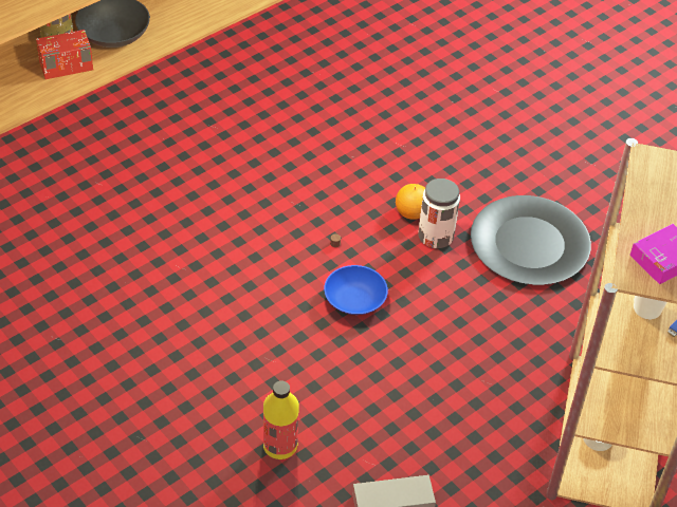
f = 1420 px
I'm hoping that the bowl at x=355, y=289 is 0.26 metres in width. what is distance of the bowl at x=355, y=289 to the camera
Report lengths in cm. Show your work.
True size ≈ 12.8 cm
Opposite edges: (325, 289), (387, 289)
Size in pixels = 387 - 325 = 62 px
Depth = focal length * true size / size in pixels = 1420 * 12.8 / 62 = 293.2 cm
